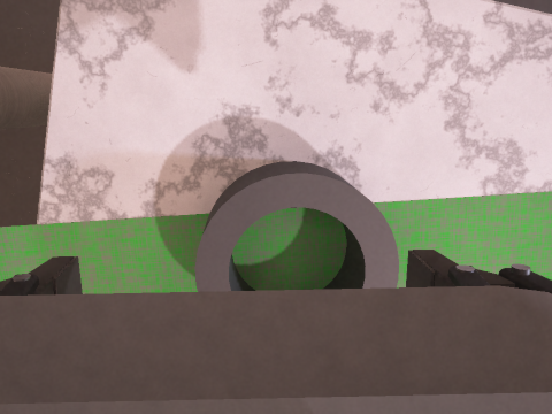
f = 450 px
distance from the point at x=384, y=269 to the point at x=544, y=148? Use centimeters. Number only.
13.5
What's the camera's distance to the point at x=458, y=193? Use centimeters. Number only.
29.6
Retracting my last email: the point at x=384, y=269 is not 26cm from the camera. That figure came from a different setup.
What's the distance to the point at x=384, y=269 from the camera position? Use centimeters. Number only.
25.3
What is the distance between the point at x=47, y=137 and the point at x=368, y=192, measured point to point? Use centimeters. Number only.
20.6
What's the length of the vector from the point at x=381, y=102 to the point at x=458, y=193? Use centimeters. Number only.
7.8
